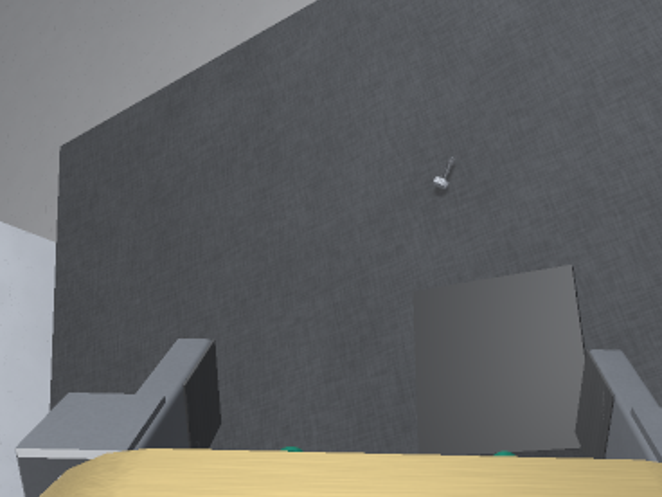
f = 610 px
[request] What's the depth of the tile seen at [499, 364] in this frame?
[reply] The tile seen at [499, 364] is at a depth of 33 cm.
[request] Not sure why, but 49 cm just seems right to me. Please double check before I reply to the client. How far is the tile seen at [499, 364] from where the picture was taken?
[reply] The tile seen at [499, 364] sits 33 cm from the camera.
